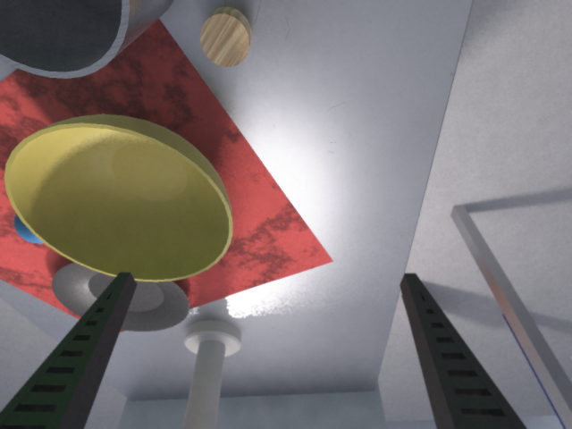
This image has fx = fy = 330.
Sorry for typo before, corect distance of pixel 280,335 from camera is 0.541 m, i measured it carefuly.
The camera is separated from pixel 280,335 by 0.541 m.
